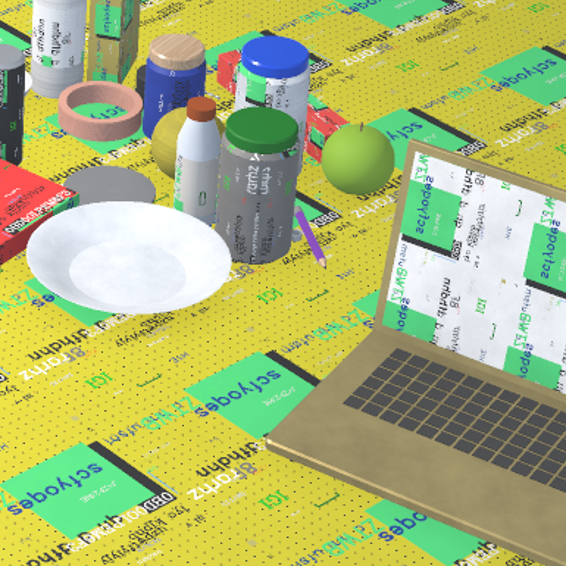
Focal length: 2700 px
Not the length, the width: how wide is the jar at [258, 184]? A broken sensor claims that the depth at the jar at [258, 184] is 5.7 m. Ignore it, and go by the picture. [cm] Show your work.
Depth ≈ 273.1 cm
Opposite edges: (218, 182), (296, 188)
Size in the image = √((296 − 218)² + (188 − 182)²) = 78 px
True size = depth × size in the image / focal length = 273.1 × 78 / 2700 = 7.9 cm
